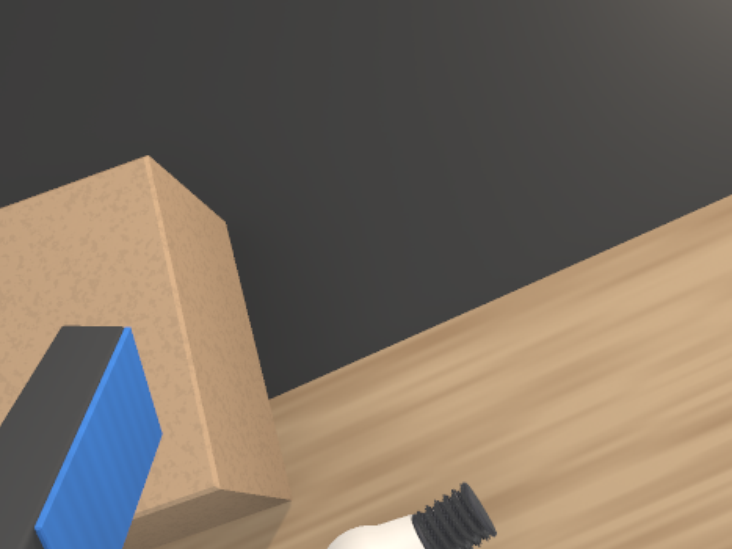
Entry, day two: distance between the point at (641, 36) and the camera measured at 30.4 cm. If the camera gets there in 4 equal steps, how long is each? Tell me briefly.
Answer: That would be 7.6 cm.
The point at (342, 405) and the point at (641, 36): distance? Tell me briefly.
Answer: Straight line: 16.3 cm.
